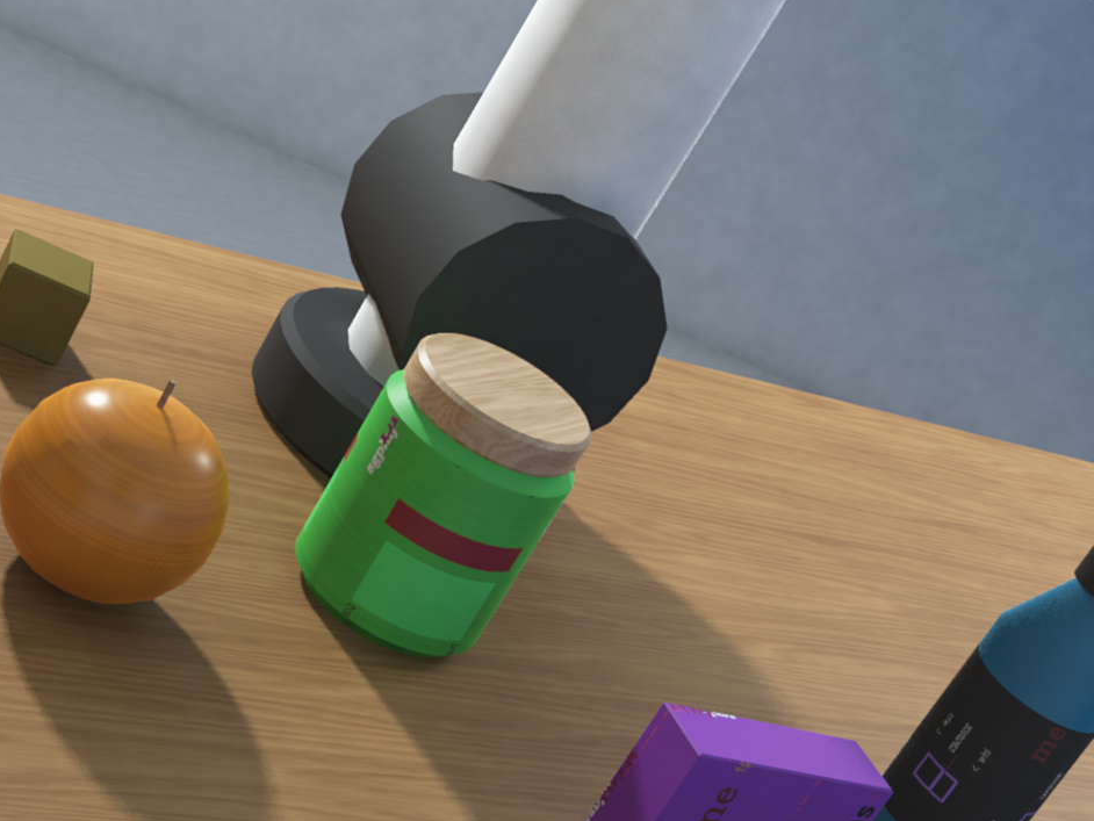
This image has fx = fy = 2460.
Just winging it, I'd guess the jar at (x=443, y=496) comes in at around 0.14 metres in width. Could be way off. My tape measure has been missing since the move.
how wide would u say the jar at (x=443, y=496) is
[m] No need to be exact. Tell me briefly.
Measured across, the jar at (x=443, y=496) comes to 0.07 metres.
